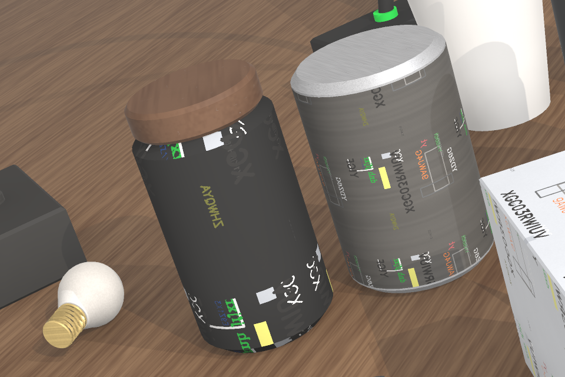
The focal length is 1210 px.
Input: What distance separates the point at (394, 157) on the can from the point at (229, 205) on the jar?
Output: 77 millimeters
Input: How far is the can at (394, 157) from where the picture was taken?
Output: 540 millimeters
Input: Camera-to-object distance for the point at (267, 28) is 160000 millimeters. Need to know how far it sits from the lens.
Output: About 1057 millimeters, going by the photo. Is 160000 millimeters a typo?
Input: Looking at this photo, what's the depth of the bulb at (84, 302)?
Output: 615 millimeters
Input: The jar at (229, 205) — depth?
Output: 529 millimeters
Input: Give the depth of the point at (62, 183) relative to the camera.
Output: 854 millimeters
